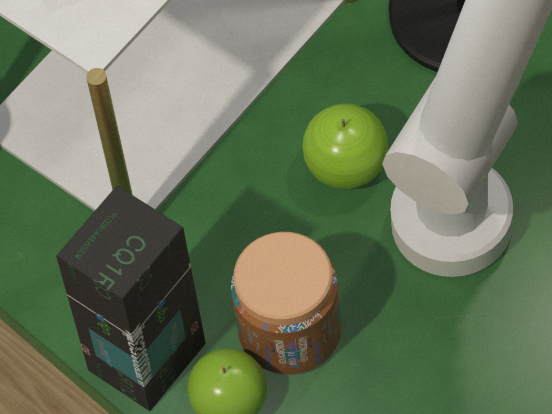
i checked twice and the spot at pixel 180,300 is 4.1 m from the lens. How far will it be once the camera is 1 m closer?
It works out to 3.1 m.

